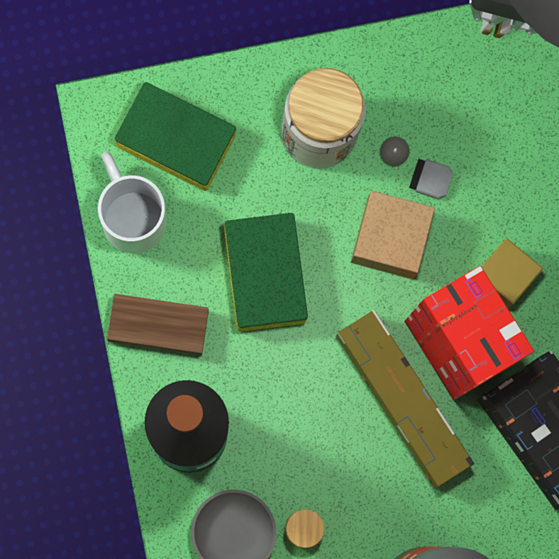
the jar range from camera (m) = 1.69
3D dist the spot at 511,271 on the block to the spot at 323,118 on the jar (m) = 0.24
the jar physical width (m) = 0.07
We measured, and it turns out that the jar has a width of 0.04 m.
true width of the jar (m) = 0.04
